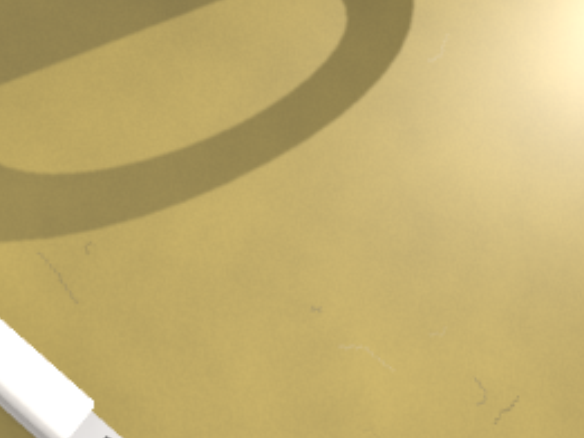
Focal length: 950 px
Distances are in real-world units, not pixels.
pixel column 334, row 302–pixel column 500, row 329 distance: 39 mm
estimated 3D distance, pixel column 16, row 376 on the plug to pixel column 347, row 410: 73 mm
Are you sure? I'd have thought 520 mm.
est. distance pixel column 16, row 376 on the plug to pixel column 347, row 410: 73 mm
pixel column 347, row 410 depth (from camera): 209 mm
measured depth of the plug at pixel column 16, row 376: 169 mm
